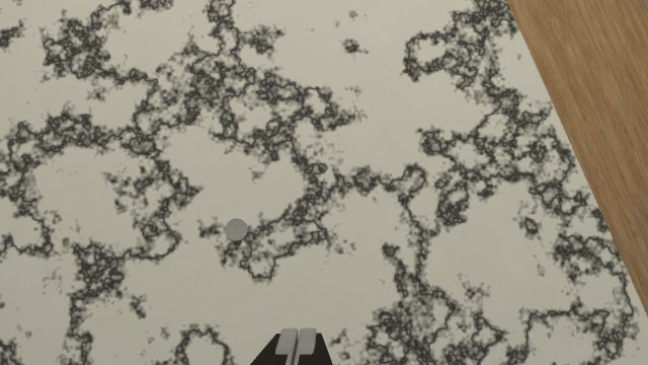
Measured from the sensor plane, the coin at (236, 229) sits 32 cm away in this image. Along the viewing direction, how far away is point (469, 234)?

roughly 33 cm

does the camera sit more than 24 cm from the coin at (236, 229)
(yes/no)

yes

